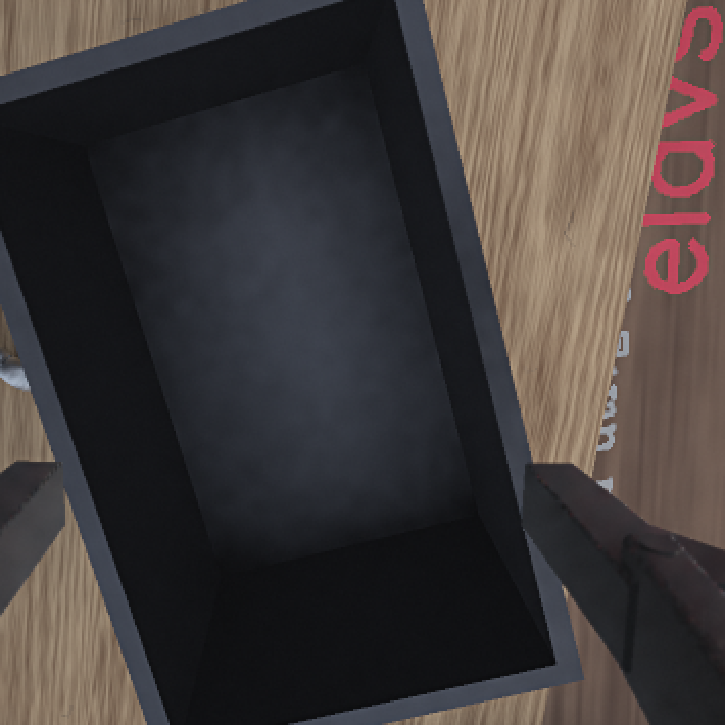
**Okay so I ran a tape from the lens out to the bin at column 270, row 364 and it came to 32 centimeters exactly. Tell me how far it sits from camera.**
That's given as 32 centimeters.

